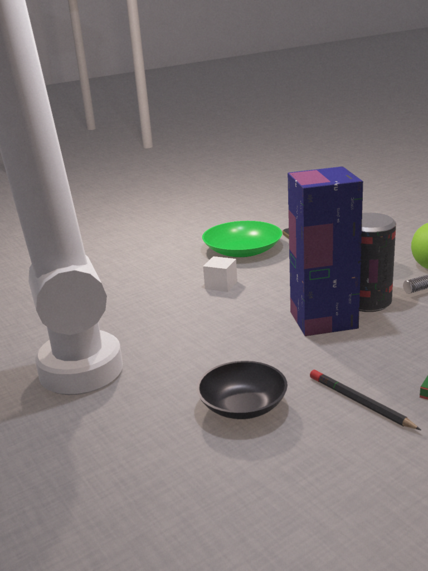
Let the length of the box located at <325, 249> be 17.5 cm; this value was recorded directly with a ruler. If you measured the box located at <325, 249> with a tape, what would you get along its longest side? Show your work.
True size ≈ 17.5 cm, as given
So the length is 17.5 cm.
